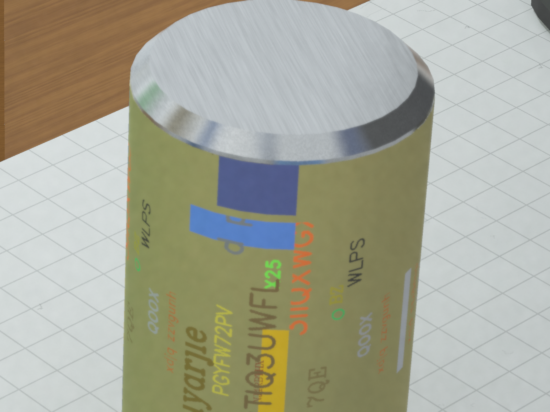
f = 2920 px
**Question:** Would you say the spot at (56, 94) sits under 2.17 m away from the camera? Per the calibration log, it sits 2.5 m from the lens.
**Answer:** No.

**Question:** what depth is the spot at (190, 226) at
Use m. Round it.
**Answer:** 0.74

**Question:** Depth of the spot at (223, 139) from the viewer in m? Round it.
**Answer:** 0.73

